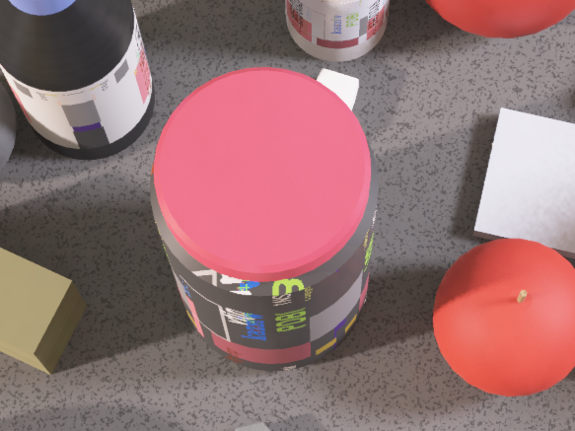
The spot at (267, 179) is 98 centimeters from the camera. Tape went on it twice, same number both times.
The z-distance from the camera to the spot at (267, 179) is 98 centimeters.
